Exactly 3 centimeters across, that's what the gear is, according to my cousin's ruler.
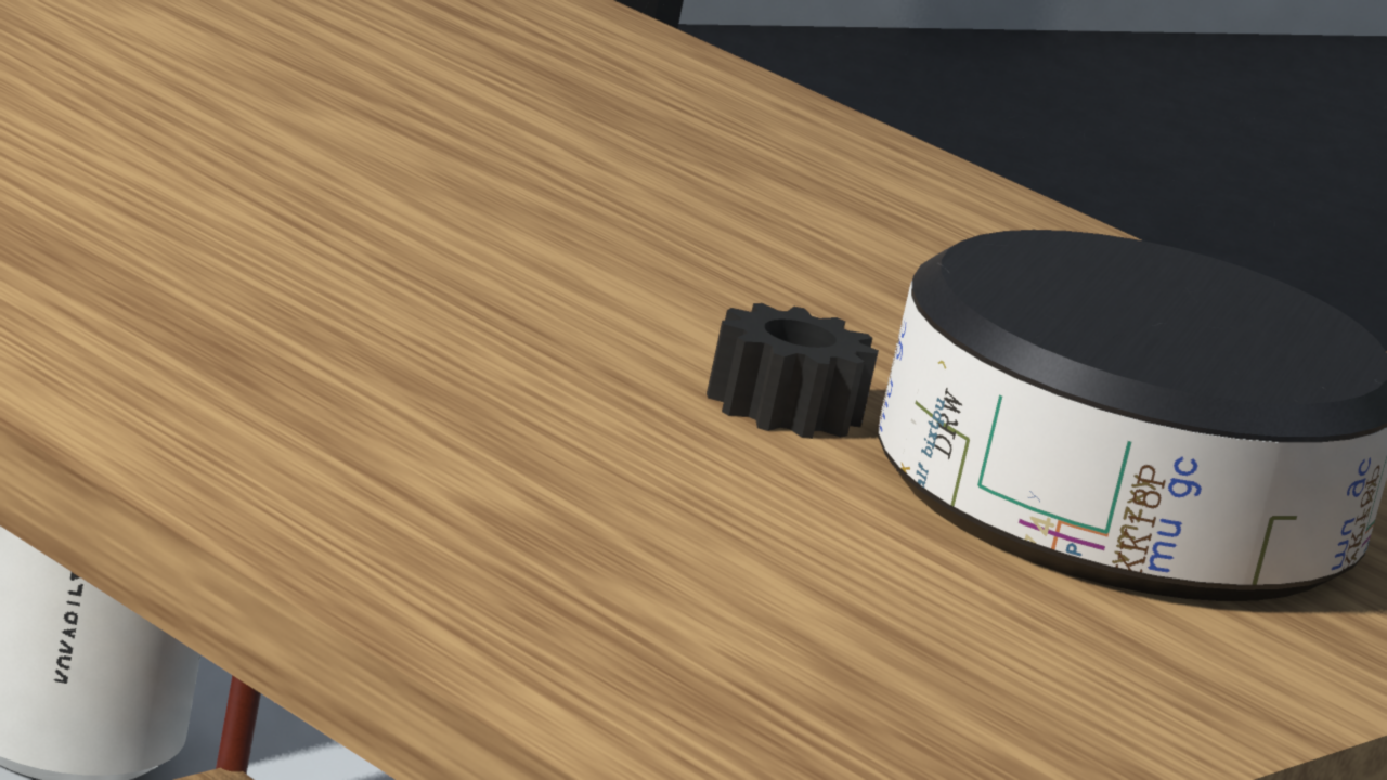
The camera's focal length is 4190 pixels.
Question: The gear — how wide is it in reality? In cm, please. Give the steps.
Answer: True size ~ 3.0 cm (your figure)
So the width is 3.0 cm.
